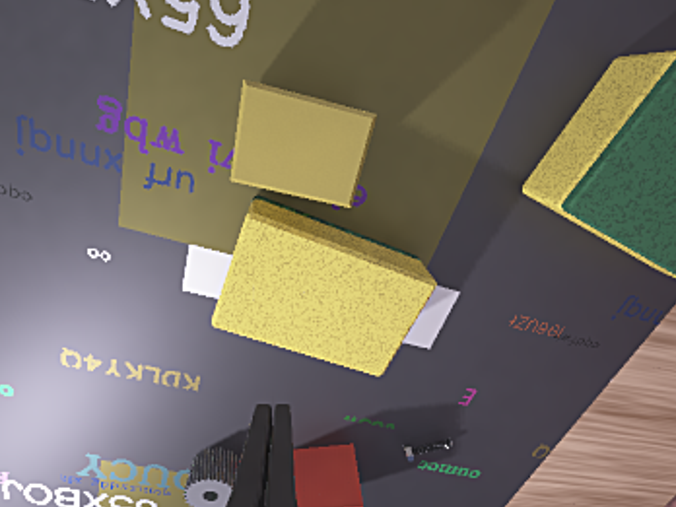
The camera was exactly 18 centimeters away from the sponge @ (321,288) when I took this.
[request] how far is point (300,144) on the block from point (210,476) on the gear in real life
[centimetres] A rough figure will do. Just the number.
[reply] 23
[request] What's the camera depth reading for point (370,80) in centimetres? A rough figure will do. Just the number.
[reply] 18
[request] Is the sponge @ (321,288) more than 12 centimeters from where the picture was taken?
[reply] yep
